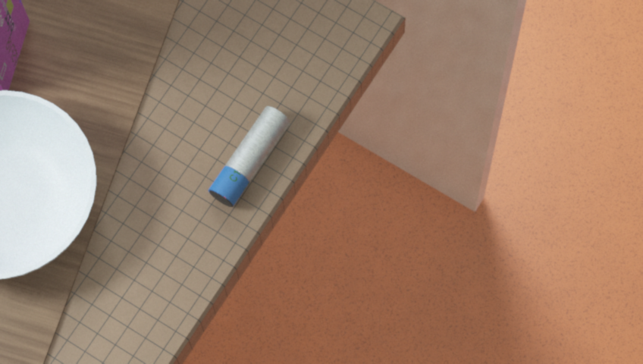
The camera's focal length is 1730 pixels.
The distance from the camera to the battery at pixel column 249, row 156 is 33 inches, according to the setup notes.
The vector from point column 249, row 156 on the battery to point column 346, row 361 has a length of 26.8 inches.
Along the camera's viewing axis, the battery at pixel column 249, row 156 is 33 inches out.
